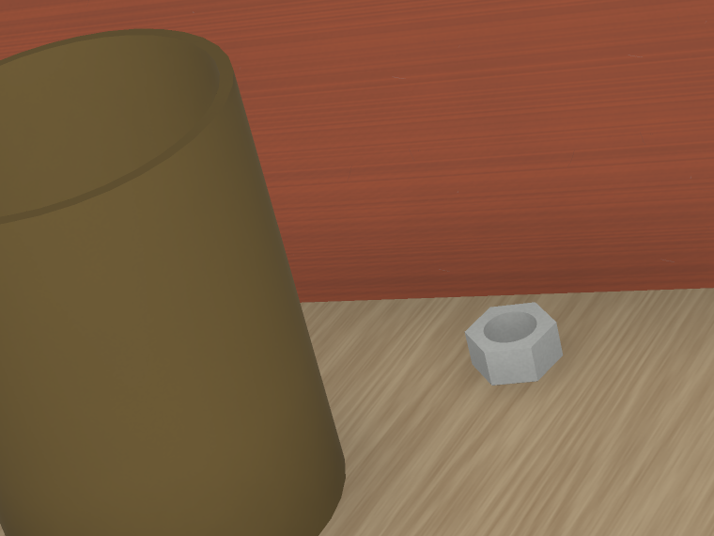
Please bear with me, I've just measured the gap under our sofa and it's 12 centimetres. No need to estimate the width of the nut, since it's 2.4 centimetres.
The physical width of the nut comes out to 2.4 centimetres.
